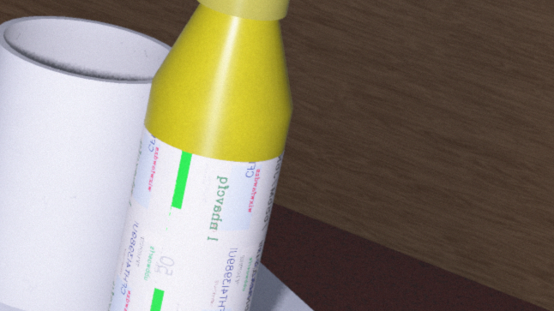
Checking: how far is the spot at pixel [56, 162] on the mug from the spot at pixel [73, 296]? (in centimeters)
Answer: About 5.1 centimetres
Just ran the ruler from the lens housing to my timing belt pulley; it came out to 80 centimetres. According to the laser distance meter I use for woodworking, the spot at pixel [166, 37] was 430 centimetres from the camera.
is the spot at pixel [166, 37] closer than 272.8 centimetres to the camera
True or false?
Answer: False
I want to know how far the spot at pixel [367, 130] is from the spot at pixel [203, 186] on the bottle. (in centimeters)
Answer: About 344.3 centimetres
